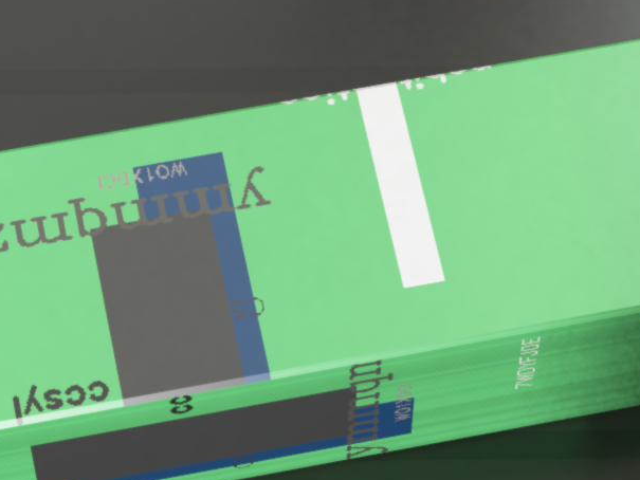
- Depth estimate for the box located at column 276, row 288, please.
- Somewhere near 463 mm.
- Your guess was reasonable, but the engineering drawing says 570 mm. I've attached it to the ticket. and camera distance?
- No need to estimate: it's 570 mm.
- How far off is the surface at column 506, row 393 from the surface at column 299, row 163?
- I get 58 mm.
